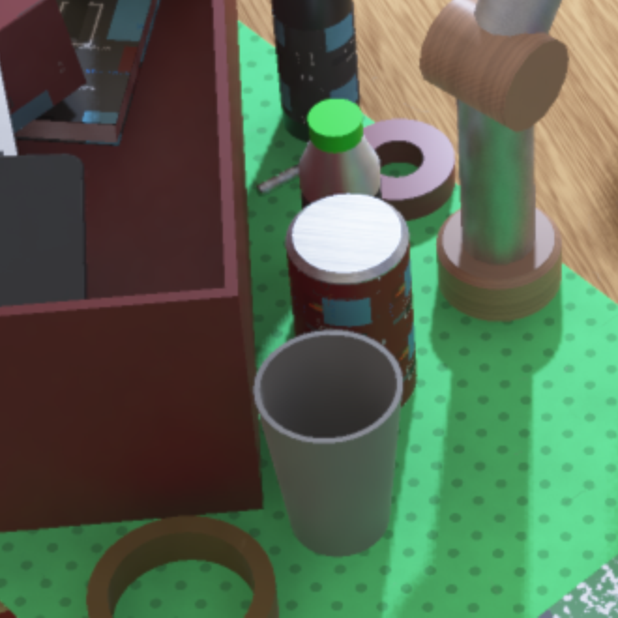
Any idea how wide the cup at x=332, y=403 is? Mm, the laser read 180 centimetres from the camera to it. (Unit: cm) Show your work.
Depth = 180.0 cm (your figure)
Edge pixels: (268, 442), (396, 442)
Apparent size = 396 − 268 = 128 px
Focal length ≈ 2910 px
True size = depth × apparent size ÷ focal length = 180.0 × 128 ÷ 2910 = 7.9 cm
